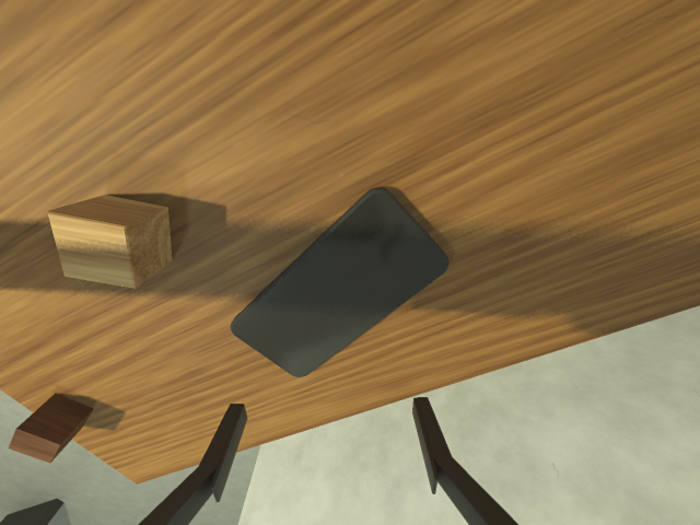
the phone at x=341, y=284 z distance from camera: 7.6 inches.
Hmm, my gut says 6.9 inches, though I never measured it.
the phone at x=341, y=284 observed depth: 7.6 inches.
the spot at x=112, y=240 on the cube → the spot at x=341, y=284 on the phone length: 5.1 inches.
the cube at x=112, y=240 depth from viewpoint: 5.8 inches.
